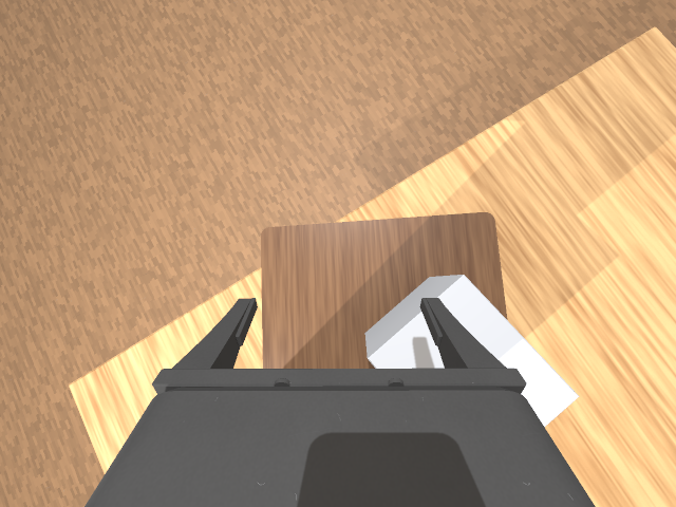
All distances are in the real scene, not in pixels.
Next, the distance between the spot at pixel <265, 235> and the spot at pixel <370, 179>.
86.5 centimeters
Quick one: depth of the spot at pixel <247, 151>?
111.8 centimeters
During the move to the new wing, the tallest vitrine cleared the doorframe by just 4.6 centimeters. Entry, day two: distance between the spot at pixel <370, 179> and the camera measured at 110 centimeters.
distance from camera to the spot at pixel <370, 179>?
110 centimeters
